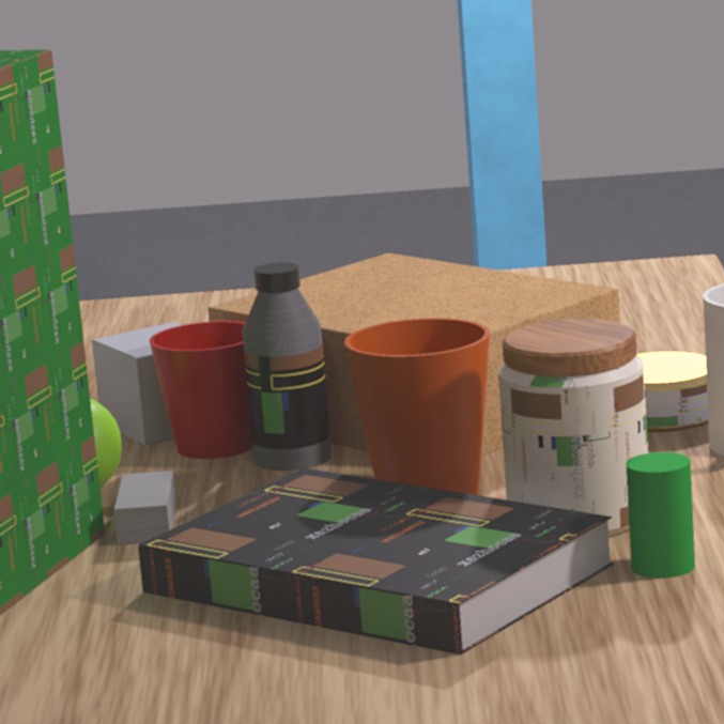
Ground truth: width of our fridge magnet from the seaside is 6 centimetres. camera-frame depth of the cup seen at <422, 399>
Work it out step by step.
Real span ≈ 7.9 cm
Edge pixels: (357, 399), (483, 407)
Span in pixels = √((483 - 357)² + (407 - 399)²) = 126 px
Focal length ≈ 2710 px
Depth = focal length × real span / span in pixels = 2710 × 7.9 / 126 = 169.9 cm
